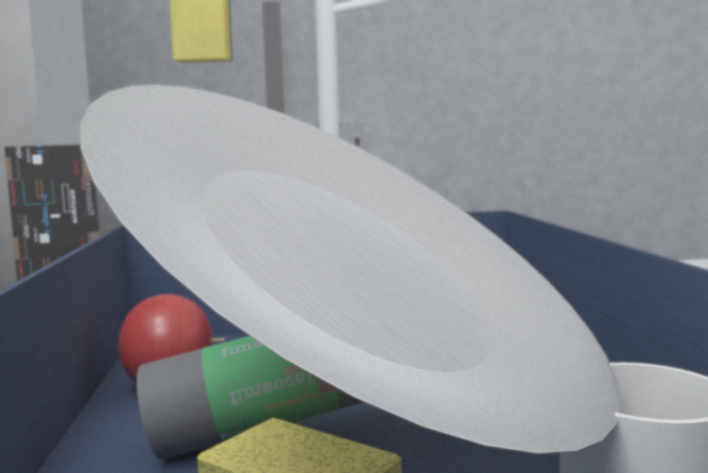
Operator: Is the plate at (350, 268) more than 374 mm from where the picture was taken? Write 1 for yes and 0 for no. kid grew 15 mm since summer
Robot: 0
